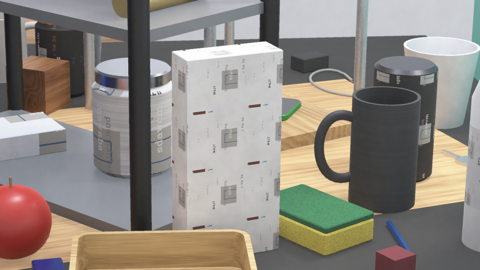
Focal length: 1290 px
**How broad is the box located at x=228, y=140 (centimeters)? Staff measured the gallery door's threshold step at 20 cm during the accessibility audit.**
Around 9.7 cm across.

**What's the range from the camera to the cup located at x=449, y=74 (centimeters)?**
149.3 cm.

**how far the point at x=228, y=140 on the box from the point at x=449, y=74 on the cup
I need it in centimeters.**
45.4 cm

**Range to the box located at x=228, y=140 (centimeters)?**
The box located at x=228, y=140 sits about 112.3 cm away.

